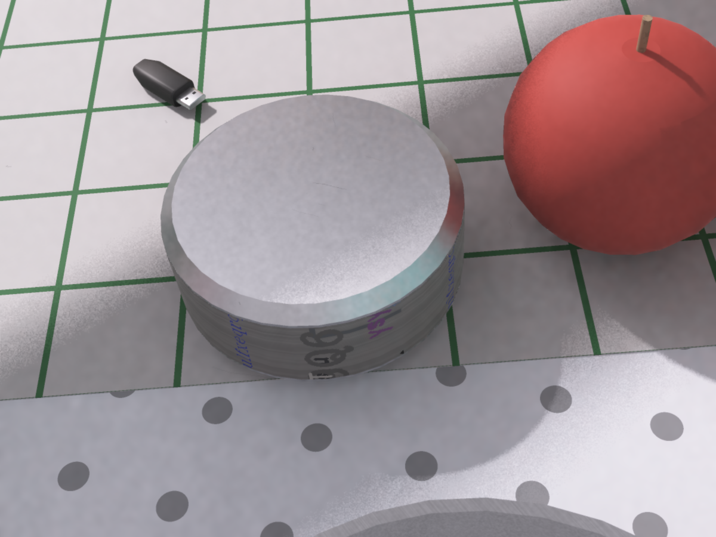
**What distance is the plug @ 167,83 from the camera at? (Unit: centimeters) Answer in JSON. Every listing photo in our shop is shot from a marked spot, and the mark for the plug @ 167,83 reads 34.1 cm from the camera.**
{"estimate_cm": 34.1}

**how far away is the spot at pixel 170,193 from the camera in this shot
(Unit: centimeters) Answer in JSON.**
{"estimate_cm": 27.4}

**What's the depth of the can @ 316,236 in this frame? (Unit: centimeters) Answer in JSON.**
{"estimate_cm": 25.9}

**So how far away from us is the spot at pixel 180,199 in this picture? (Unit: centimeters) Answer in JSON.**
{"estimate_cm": 27}

